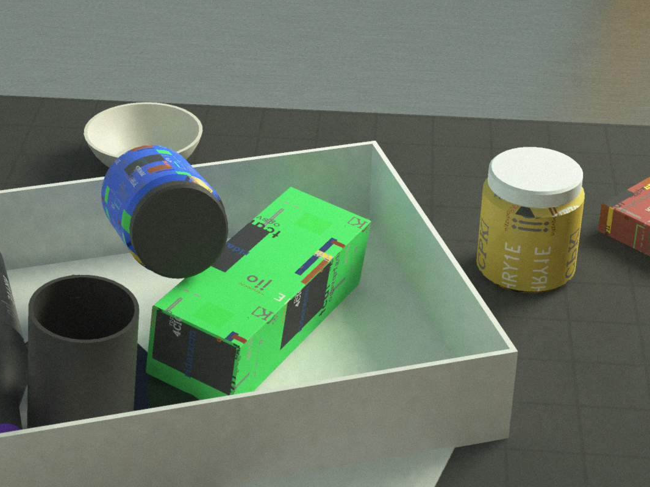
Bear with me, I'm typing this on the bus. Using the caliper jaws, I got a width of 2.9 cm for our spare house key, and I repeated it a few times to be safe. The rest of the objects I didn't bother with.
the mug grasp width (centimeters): 7
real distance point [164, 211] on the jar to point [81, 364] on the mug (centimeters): 14.9
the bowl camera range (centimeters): 148.7
